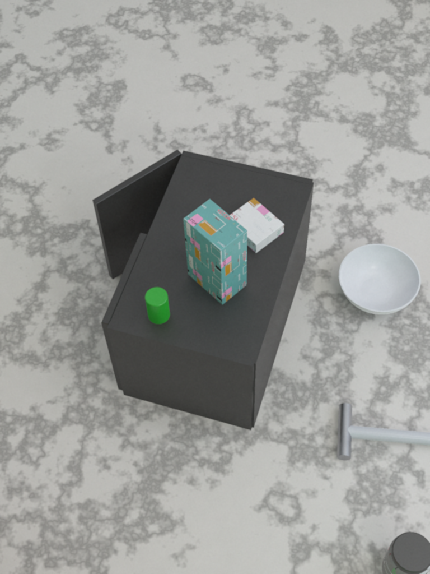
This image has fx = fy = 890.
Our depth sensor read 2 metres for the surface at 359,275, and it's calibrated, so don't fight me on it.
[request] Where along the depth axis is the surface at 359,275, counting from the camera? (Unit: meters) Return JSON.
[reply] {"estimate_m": 2}
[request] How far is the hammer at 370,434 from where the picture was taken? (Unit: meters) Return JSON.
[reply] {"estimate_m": 1.8}
